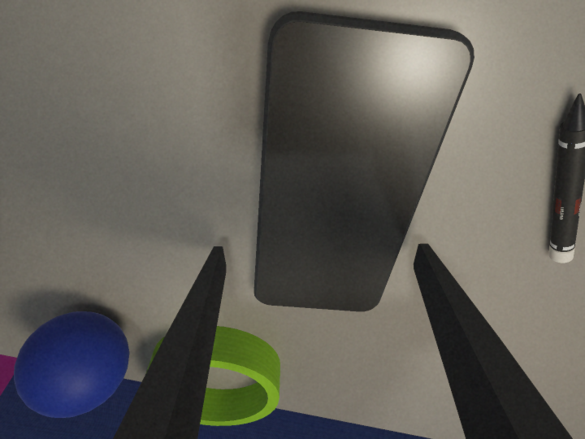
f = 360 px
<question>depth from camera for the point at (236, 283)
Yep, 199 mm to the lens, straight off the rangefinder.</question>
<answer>199 mm.</answer>
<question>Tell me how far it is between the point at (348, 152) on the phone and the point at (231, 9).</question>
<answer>Around 63 mm.</answer>
